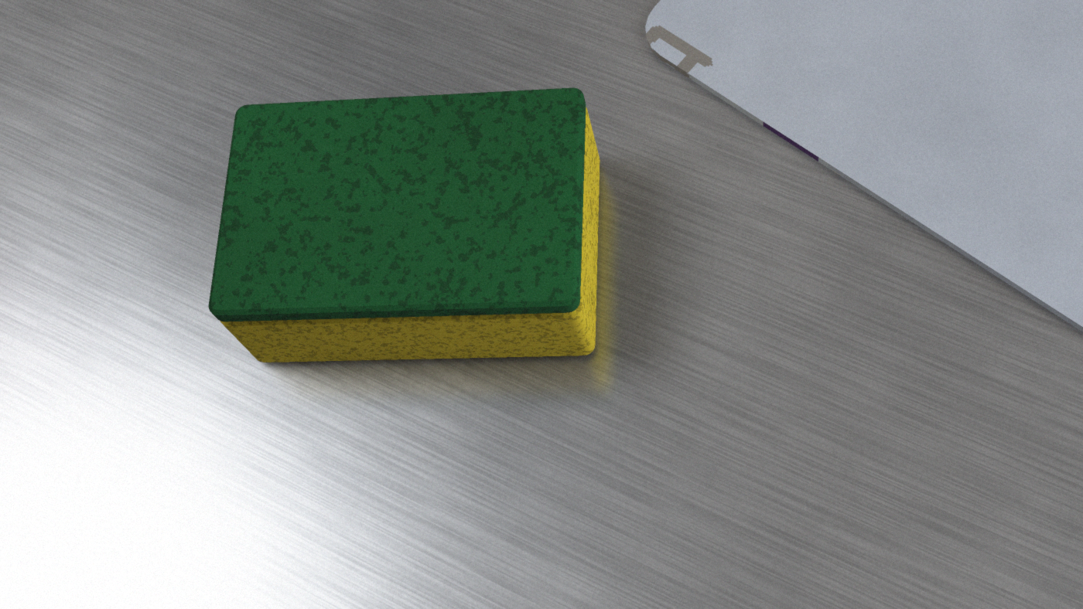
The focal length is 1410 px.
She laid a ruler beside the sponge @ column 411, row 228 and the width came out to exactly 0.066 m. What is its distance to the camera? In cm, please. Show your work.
Actual span = 6.6 cm (from the question)
Endpoints: (401, 97), (406, 359)
Span in pixels = √((406 - 401)² + (359 - 97)²) = 262 px
Depth = focal length · actual span / span in pixels = 1410 · 6.6 / 262 = 35.5 cm
